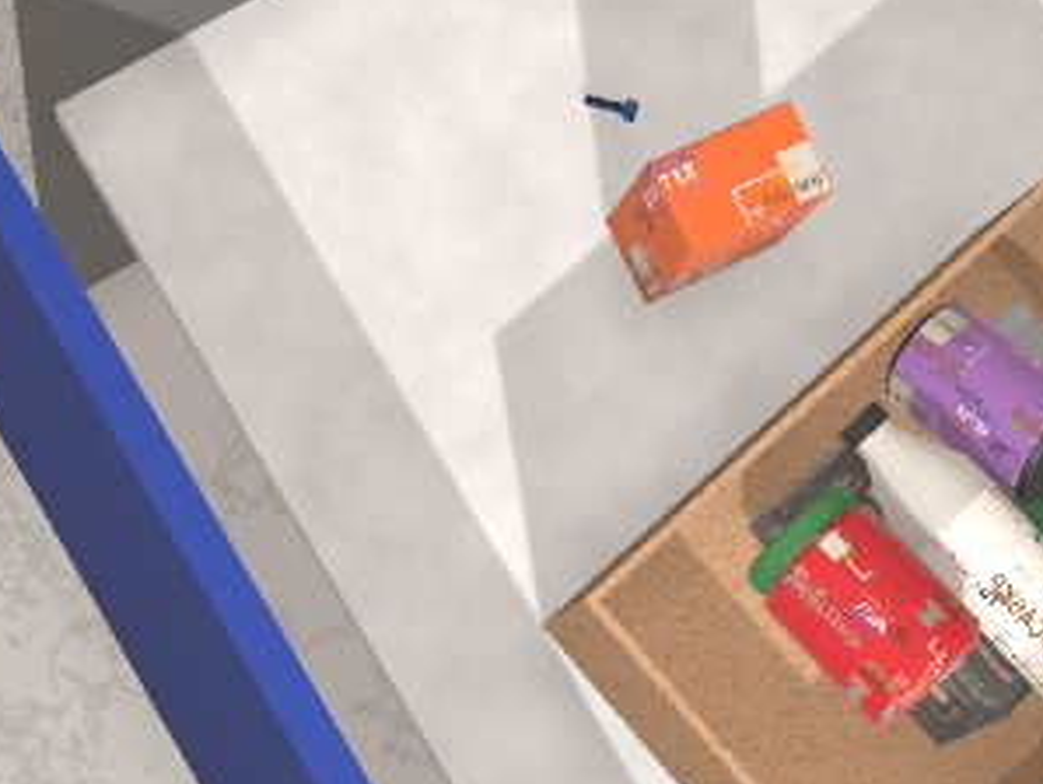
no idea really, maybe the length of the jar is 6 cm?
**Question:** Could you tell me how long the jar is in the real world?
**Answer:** 12 cm.

